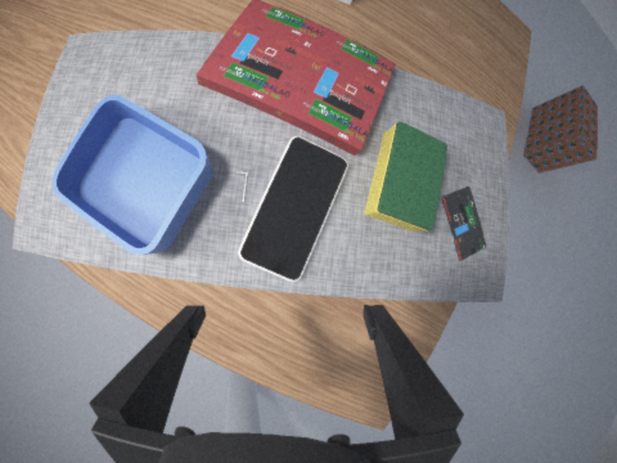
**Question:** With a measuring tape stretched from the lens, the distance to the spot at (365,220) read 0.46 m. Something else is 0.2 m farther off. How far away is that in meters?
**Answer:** 0.66 m.

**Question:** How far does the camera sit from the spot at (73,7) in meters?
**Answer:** 0.364 m.

